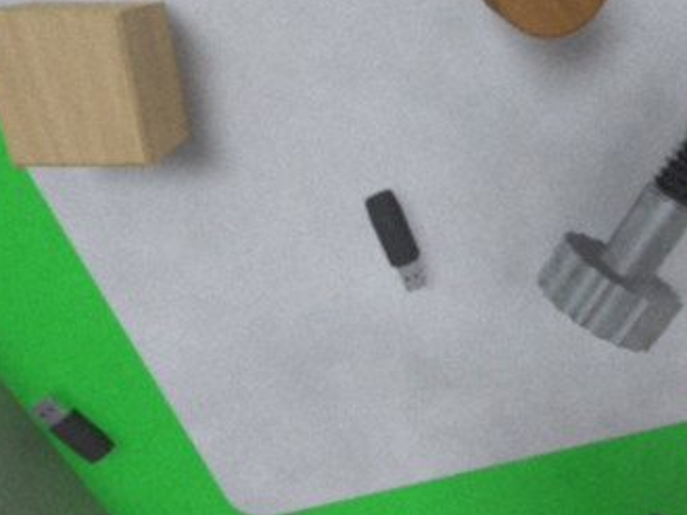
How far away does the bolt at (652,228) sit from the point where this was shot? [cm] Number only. 21
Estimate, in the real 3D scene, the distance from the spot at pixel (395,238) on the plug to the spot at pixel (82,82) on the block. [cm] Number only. 10.7
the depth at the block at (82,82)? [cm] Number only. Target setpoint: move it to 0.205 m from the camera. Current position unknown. 20
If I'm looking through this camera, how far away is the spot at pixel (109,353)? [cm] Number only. 28.7
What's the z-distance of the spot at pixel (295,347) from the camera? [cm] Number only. 27.7
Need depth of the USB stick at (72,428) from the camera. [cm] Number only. 29.2
